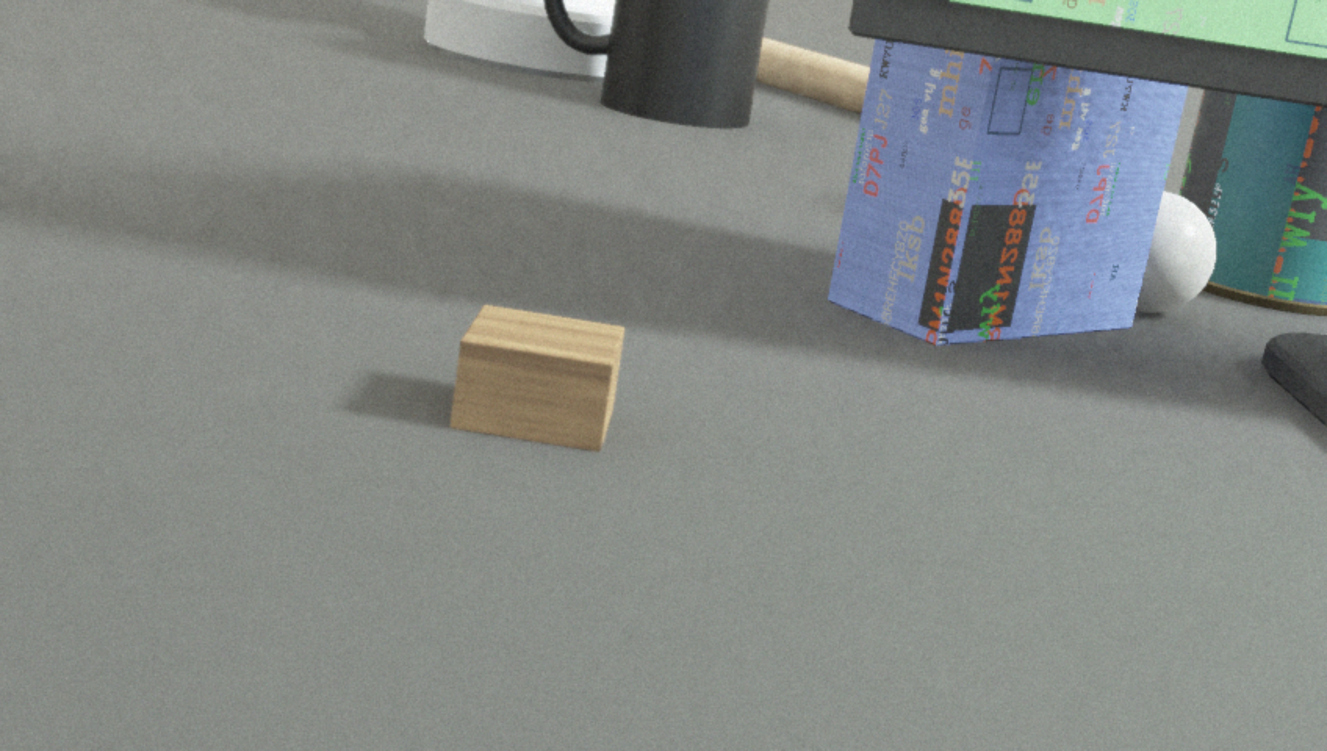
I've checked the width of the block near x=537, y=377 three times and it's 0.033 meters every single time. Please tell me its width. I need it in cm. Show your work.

Actual size = 3.3 cm, as given
Answer: 3.3 cm
